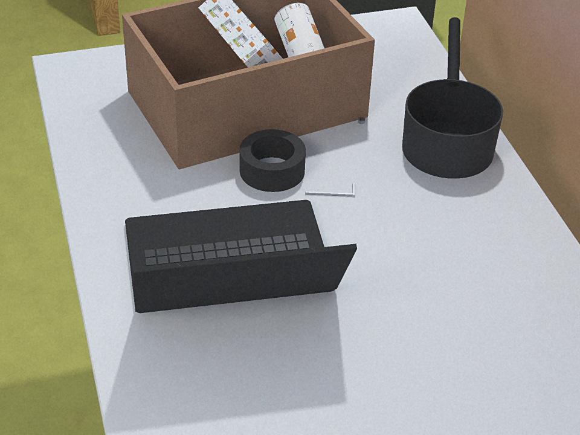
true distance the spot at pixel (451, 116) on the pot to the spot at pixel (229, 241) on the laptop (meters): 0.5
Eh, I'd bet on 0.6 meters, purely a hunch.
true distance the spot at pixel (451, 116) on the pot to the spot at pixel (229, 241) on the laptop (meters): 0.5
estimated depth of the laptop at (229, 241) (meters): 1.8
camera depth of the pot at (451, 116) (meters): 2.1
